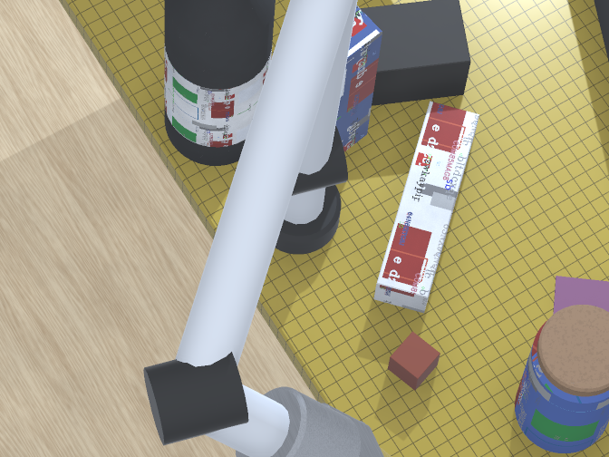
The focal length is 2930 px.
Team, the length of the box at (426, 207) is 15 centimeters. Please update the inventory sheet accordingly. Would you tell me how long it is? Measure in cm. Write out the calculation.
Real size ≈ 15.0 cm, as given
Answer: 15.0 cm
